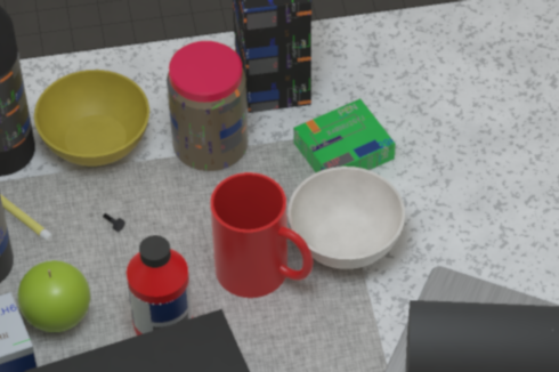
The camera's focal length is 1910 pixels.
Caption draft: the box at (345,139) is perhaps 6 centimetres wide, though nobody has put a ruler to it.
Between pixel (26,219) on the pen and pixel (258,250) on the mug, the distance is 27 centimetres.
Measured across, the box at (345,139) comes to 9 centimetres.
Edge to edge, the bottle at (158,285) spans 6 centimetres.
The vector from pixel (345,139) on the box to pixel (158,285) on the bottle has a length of 31 centimetres.
